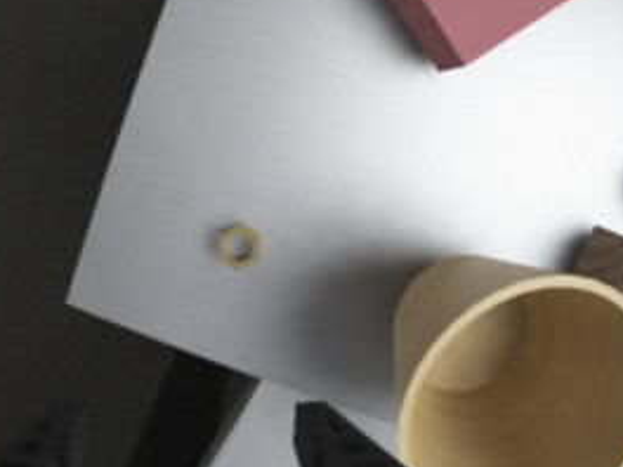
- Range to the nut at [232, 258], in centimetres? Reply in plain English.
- The camera is 24.4cm from the nut at [232, 258].
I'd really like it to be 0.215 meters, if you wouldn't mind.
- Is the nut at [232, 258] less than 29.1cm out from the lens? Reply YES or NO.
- YES
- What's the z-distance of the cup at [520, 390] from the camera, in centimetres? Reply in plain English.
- I'd say 24.6cm.
